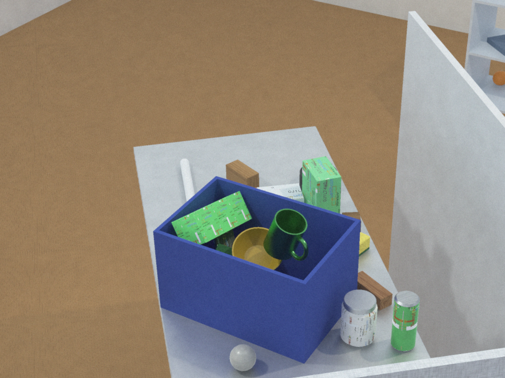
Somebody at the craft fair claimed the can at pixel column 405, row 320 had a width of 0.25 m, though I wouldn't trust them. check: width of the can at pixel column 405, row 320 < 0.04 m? no
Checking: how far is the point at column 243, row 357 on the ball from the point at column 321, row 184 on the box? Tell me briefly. Around 0.55 m, point to point.
